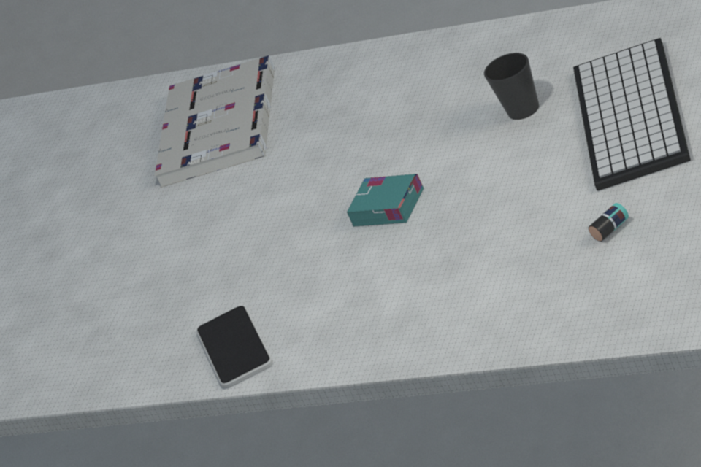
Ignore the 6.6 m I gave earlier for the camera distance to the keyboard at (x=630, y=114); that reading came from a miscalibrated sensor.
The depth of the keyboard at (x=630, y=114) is 3.62 m.
